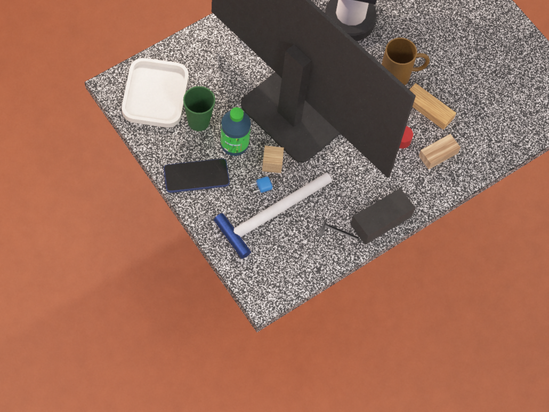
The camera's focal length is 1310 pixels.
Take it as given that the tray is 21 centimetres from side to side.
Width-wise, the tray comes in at 21 centimetres.
